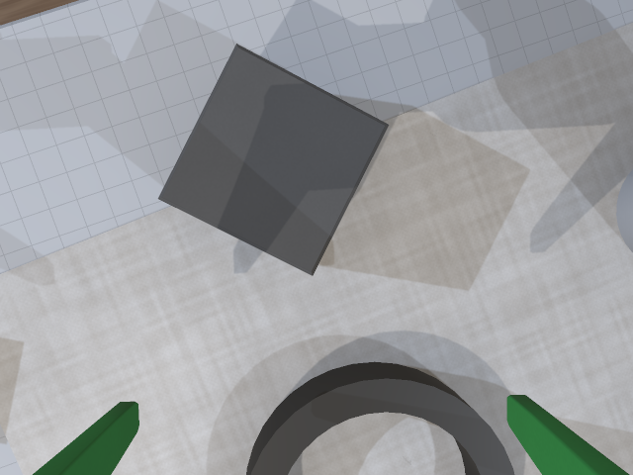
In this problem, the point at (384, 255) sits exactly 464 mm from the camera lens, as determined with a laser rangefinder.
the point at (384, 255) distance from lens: 464 mm.
